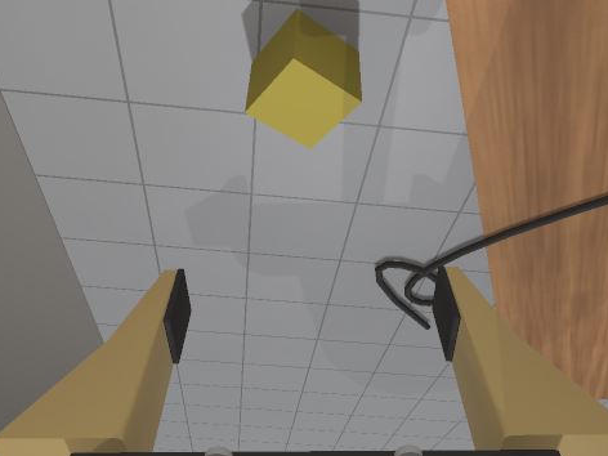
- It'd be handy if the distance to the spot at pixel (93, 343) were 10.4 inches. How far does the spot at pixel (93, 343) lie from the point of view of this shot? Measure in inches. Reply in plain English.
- The camera is 105.1 inches from the spot at pixel (93, 343).
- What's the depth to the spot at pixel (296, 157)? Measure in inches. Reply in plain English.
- Around 10.6 inches.
